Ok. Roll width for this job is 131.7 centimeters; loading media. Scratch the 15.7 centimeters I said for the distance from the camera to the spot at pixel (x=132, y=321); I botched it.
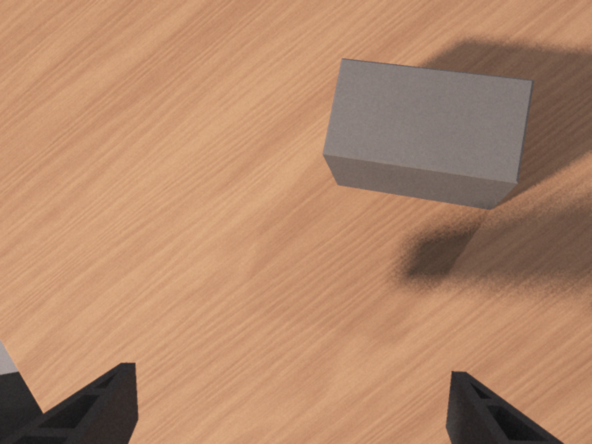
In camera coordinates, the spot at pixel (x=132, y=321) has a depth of 22.3 centimeters.
